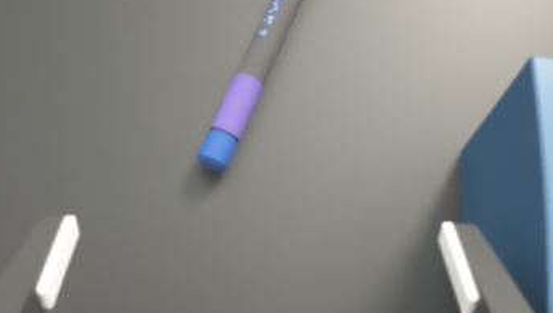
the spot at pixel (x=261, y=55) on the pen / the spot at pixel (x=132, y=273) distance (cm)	6.8
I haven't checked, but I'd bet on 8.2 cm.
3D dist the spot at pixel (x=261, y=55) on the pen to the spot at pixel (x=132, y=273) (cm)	6.8
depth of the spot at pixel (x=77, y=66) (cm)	16.8
